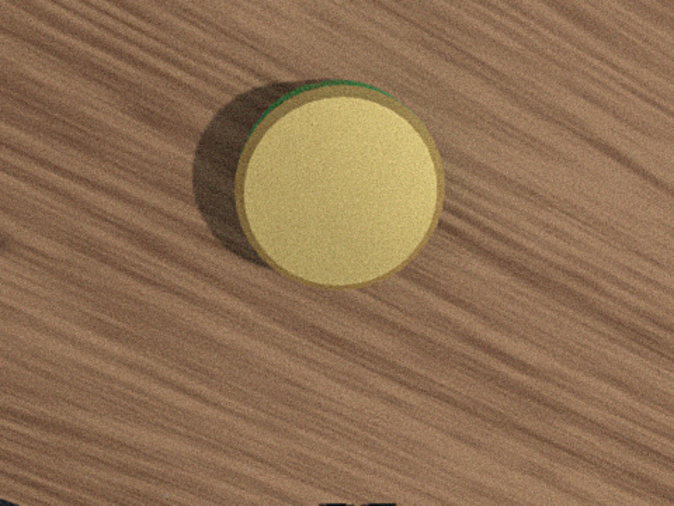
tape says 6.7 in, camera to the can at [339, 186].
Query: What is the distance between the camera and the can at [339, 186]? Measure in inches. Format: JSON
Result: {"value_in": 6.7}
